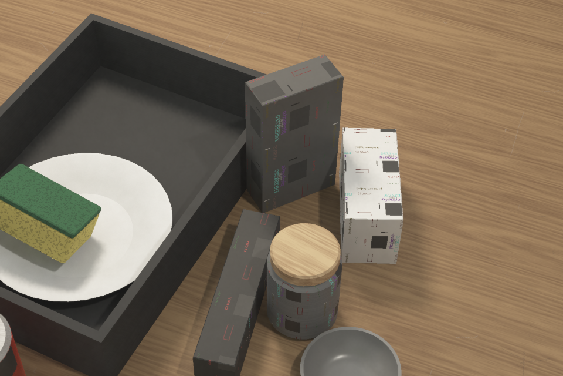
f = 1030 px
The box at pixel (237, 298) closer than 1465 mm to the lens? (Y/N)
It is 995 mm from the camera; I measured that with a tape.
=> Y
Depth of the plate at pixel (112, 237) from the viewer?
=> 1090 mm
